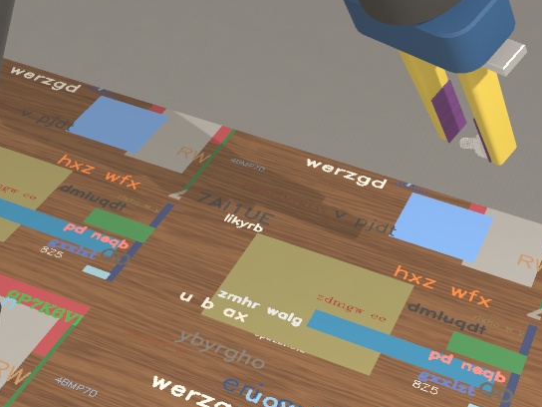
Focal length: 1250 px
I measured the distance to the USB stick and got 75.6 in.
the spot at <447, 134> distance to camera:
26.6 in
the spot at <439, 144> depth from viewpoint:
99.1 in
